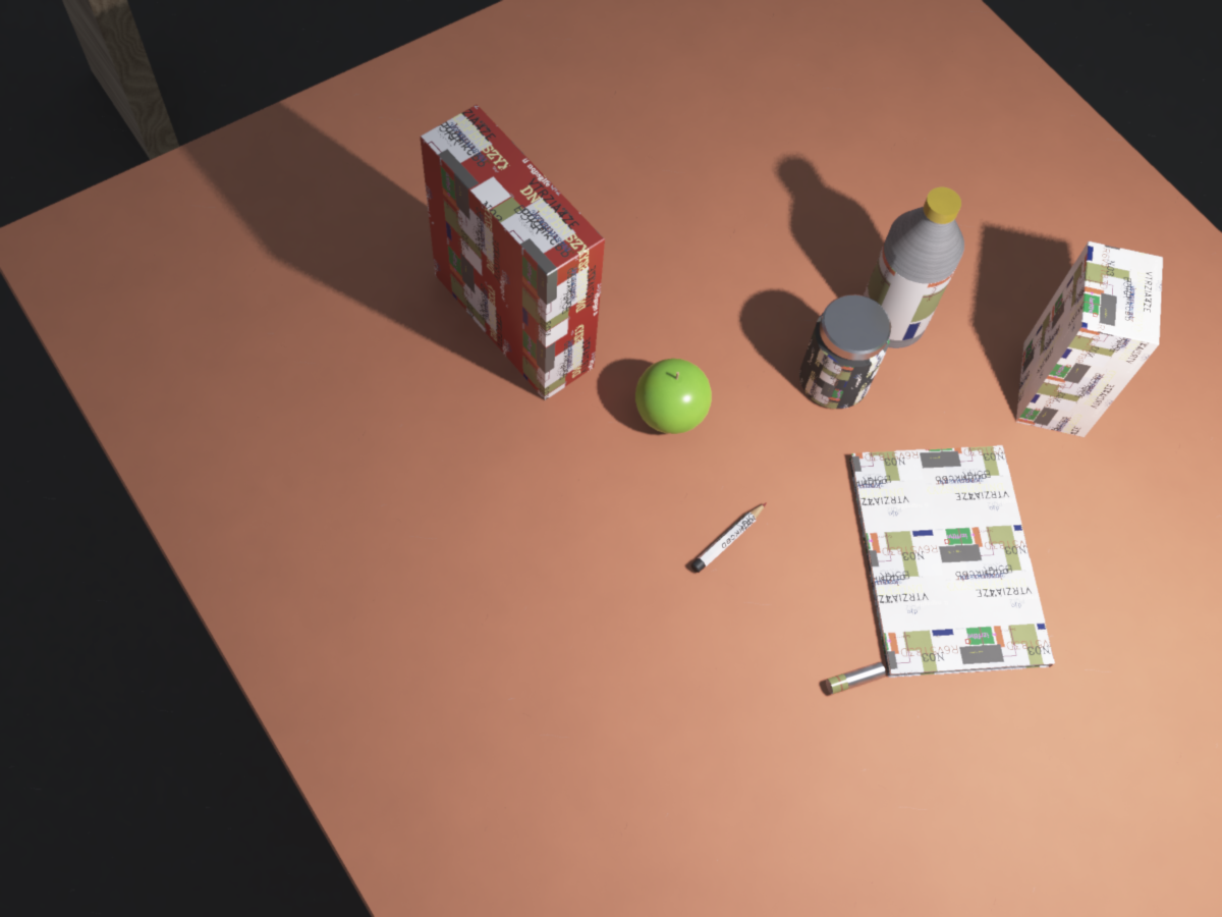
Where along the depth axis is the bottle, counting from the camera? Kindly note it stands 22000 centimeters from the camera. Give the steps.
22000 centimeters can't be right, so I'll go by the picture.
Actual size ≈ 6.7 cm
Edges: (881, 249), (948, 282)
Size in pixels = sqrt((948 - 881)^2 + (282 - 249)^2) = 75 px
Focal length ≈ 1340 px
Depth = focal length * actual size / size in pixels = 1340 * 6.7 / 75 = 119.7 cm
